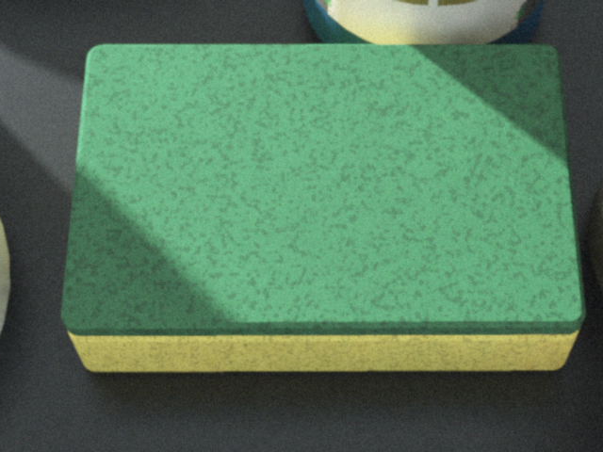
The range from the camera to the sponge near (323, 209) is 27 centimetres.
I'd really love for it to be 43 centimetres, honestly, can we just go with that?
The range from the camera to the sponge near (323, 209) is 27 centimetres.
